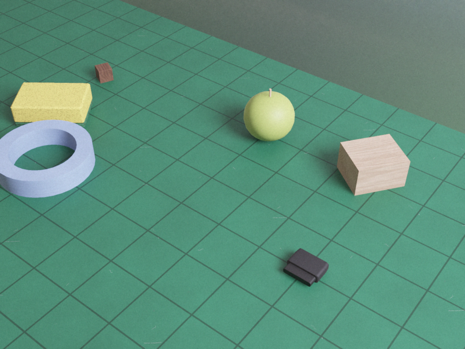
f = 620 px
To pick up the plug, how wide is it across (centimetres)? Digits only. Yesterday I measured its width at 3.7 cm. 3.7
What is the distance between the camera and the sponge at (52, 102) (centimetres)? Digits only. 79
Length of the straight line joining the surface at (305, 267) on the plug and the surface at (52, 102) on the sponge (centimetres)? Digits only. 39.4
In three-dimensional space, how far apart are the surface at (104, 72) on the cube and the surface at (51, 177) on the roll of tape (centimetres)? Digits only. 23.3
